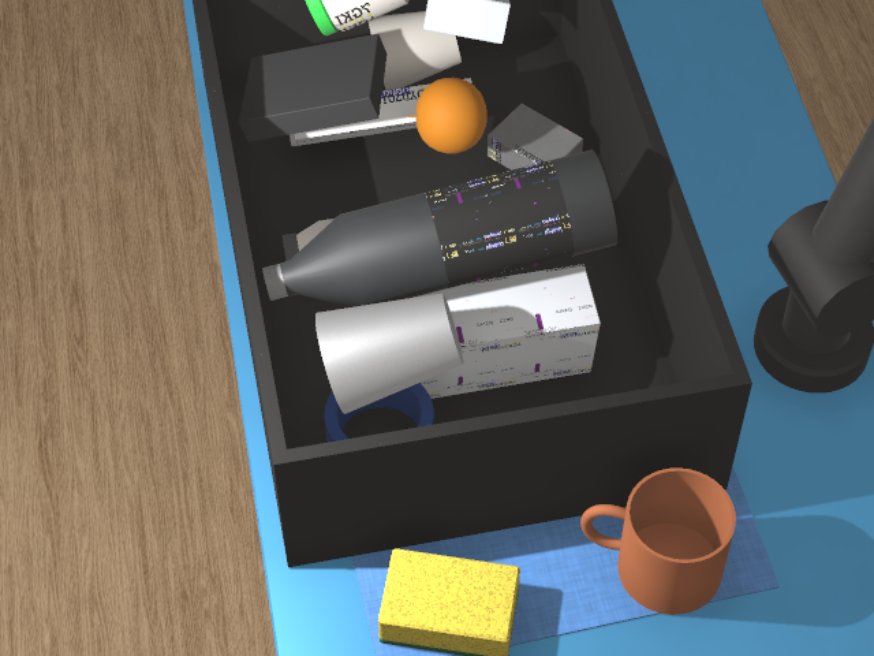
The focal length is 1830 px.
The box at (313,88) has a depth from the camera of 1.76 m.
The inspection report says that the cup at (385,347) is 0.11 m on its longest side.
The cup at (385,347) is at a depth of 1.49 m.
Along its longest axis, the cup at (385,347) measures 0.11 m.
